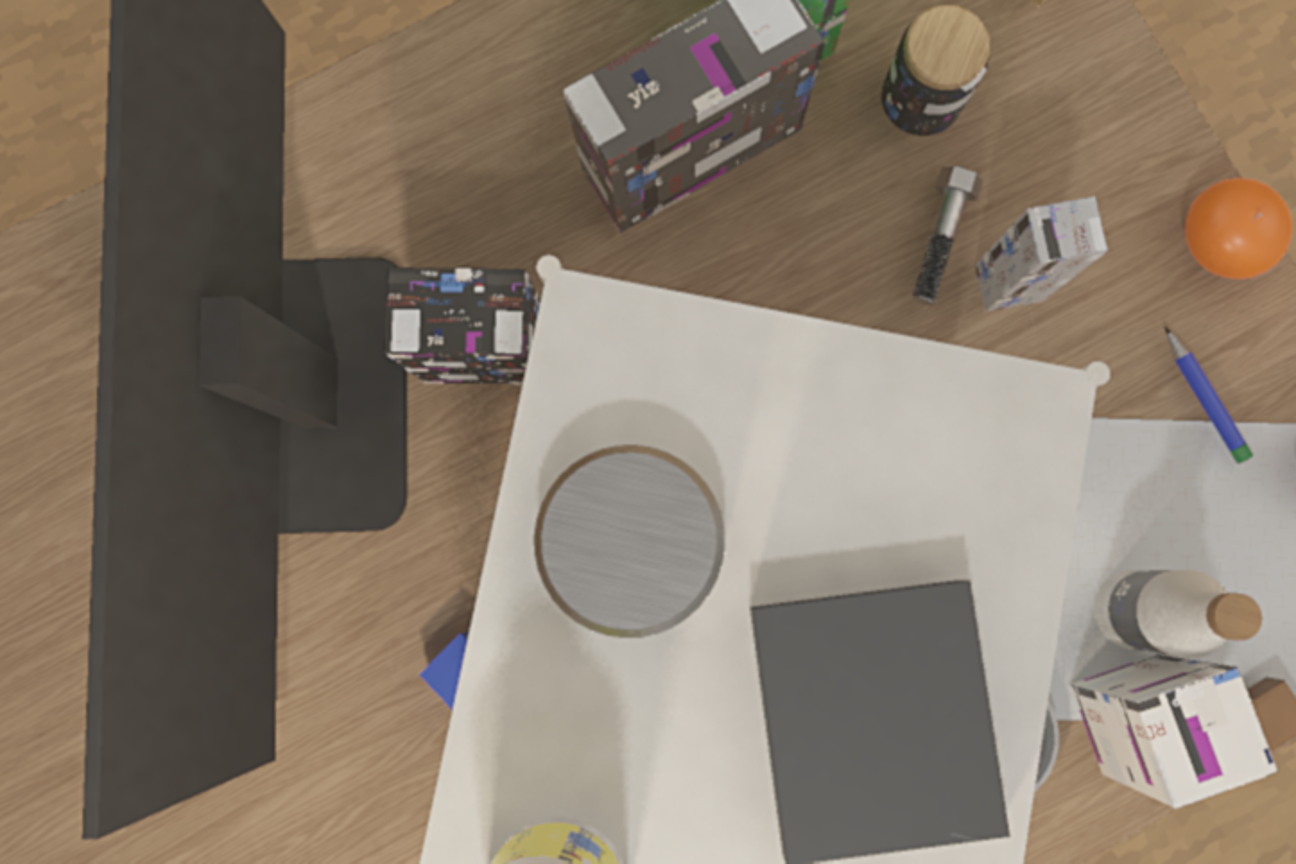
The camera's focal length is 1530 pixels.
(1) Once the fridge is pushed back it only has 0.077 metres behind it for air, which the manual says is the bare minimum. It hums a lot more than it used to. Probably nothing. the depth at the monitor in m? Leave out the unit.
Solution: 0.944
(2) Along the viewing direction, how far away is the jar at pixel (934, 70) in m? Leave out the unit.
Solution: 1.131
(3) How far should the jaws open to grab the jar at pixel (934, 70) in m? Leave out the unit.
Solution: 0.063
